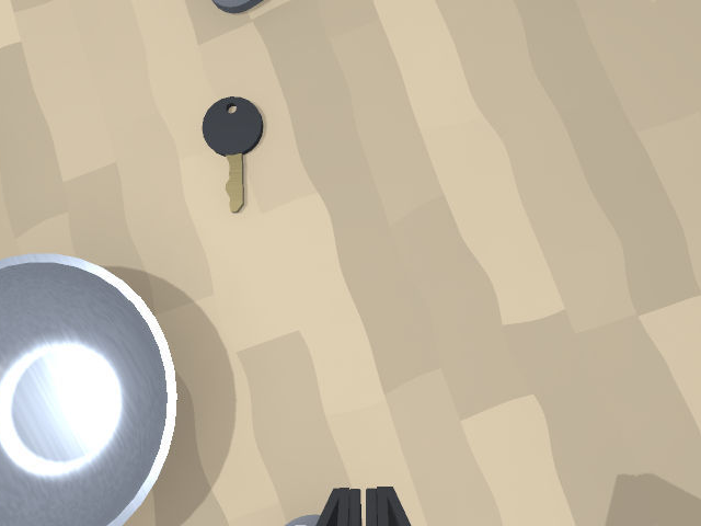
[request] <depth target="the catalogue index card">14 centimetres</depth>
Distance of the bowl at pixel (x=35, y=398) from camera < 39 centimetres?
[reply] yes
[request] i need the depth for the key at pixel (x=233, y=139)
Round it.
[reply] 28 centimetres
